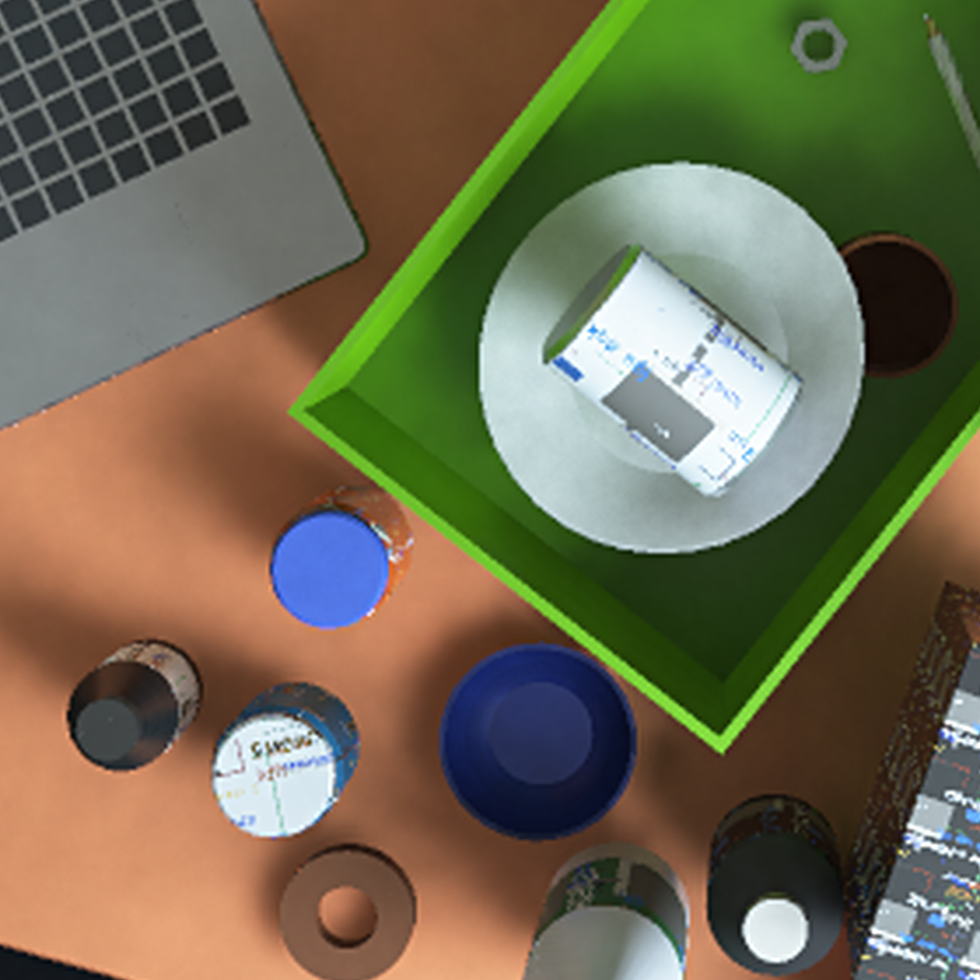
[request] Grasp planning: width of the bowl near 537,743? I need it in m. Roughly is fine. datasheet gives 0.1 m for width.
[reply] 0.1 m
